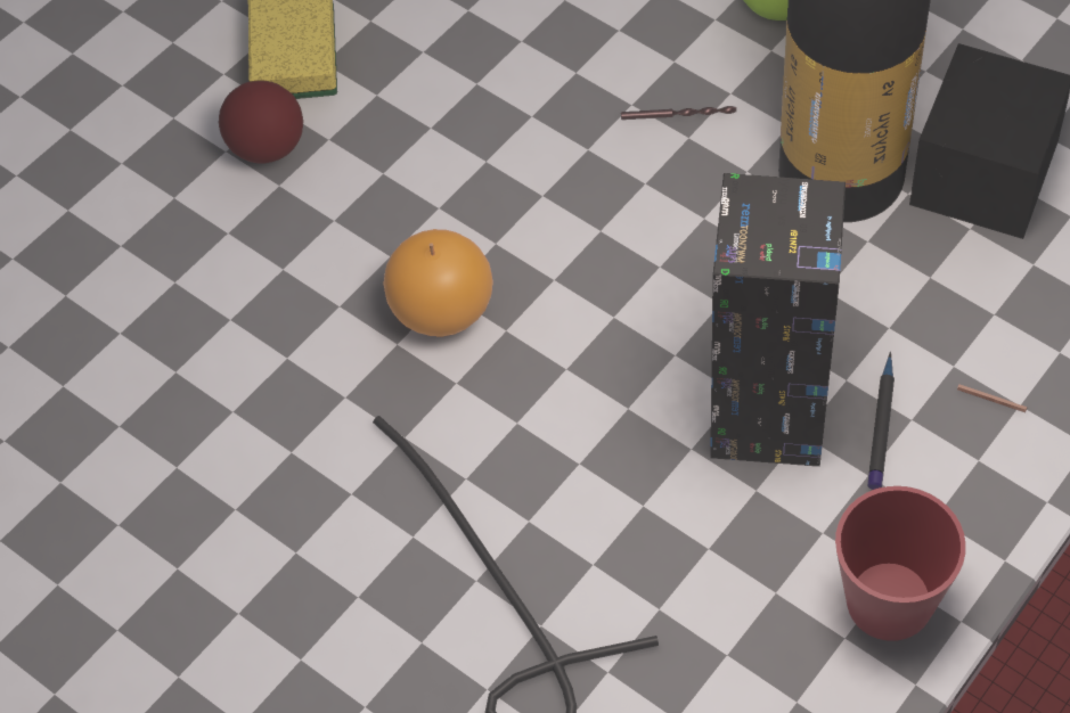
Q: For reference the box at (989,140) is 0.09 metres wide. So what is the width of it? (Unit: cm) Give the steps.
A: True size ≈ 9.0 cm (as stated)
Answer: 9.0 cm
